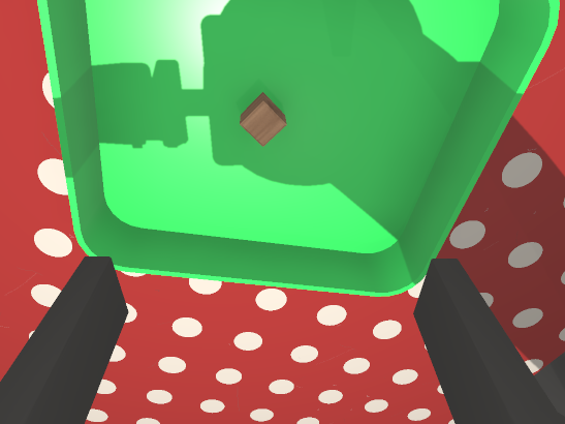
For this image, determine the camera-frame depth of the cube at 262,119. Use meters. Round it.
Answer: 0.2 m from the camera.
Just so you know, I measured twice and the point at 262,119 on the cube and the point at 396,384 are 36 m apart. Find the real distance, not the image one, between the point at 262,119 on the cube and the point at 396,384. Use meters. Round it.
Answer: That 36 m doesn't fit this picture. I'd estimate 0.3 m.
